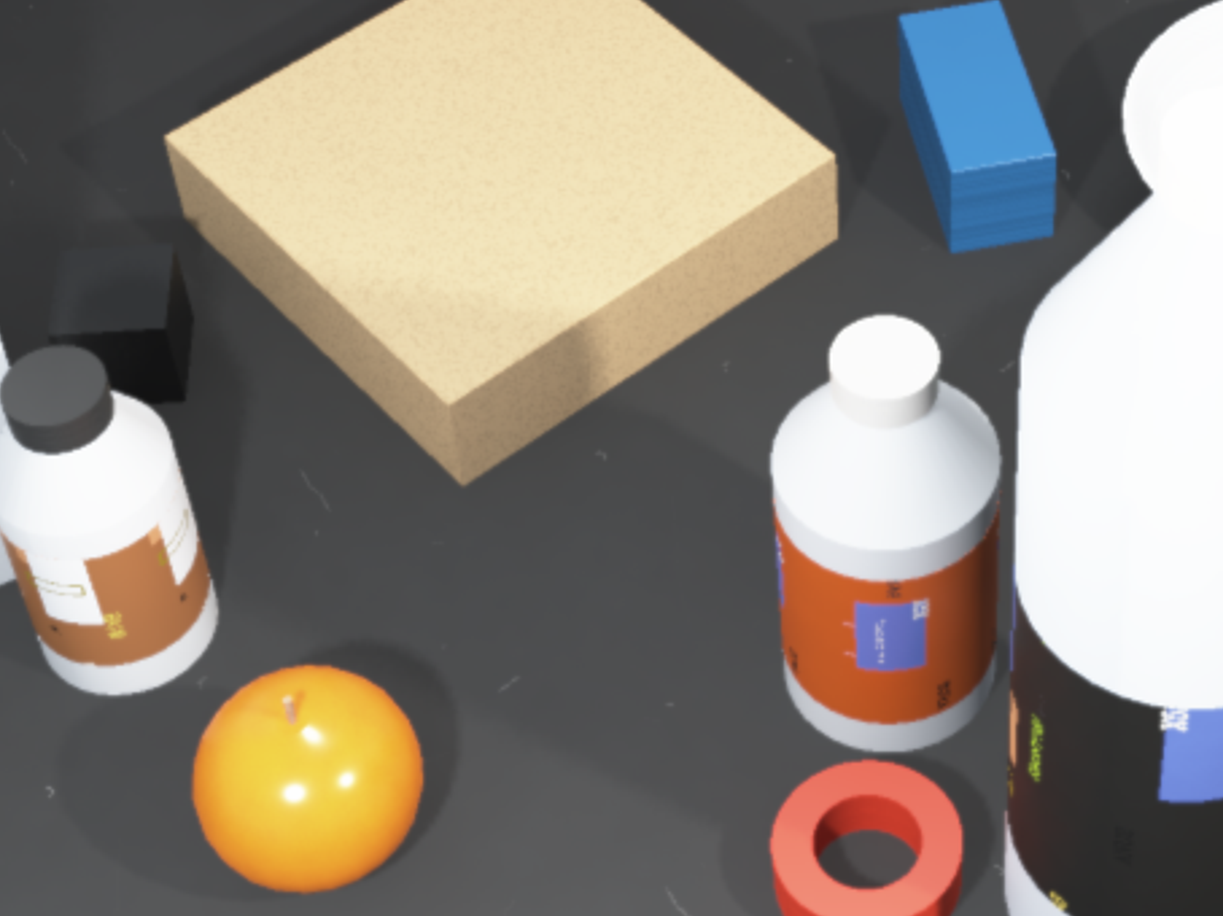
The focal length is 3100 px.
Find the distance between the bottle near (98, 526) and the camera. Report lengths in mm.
891 millimetres.
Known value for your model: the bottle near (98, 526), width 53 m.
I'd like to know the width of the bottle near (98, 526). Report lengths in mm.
53 m can't be right. It looks like about 53 millimetres.
